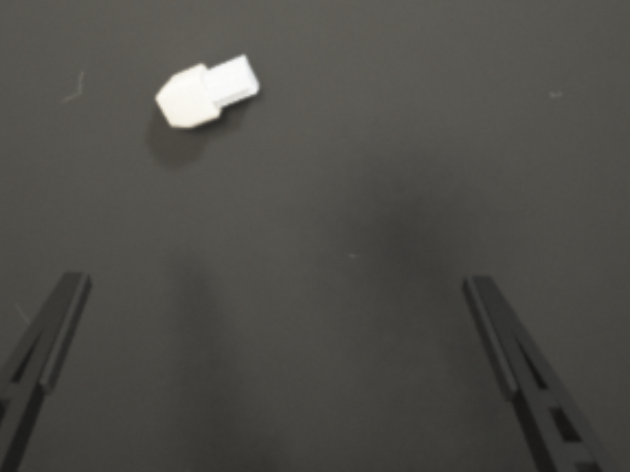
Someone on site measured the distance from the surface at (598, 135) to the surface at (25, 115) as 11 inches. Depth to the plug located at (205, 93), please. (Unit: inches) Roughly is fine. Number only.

9

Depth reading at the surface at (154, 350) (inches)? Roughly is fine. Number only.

14

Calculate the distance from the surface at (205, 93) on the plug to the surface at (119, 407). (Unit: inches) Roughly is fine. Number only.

10

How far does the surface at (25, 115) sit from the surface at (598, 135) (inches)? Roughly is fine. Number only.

11

